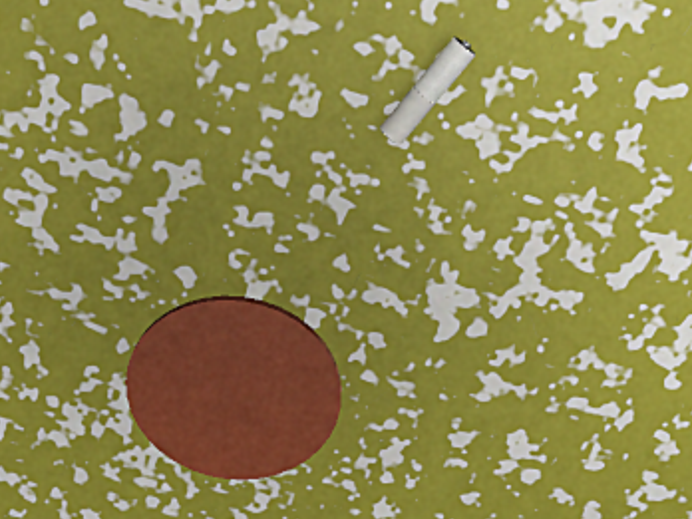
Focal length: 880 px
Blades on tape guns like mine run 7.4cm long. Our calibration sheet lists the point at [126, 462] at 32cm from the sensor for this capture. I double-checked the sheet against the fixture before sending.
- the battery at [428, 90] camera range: 24.8cm.
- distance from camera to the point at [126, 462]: 32cm.
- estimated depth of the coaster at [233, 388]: 30.1cm.
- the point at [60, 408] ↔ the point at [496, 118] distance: 18cm.
